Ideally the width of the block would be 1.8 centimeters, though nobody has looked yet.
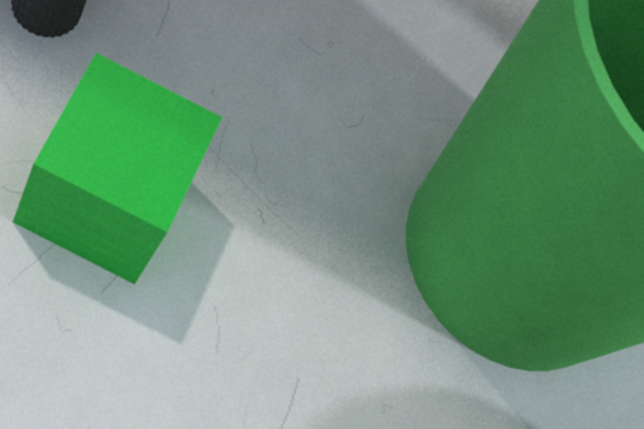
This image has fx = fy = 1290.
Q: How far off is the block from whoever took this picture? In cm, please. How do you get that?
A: True size ≈ 3.4 cm
Edges: (49, 134), (181, 202)
Size in pixels = √((181 − 49)² + (202 − 134)²) = 148 px
Distance = focal length × true size ÷ size in pixels = 1290 × 3.4 ÷ 148 = 29.6 cm
